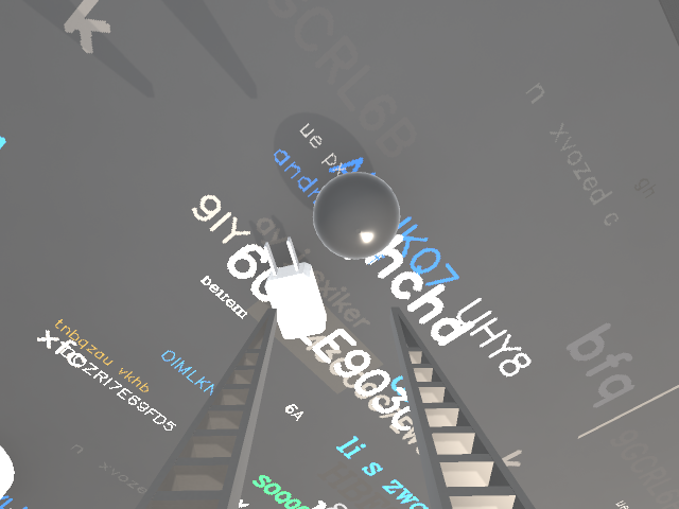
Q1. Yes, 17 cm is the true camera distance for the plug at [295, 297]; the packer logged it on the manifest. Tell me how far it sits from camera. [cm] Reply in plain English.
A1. Measured from the camera, the plug at [295, 297] is 17 cm away.

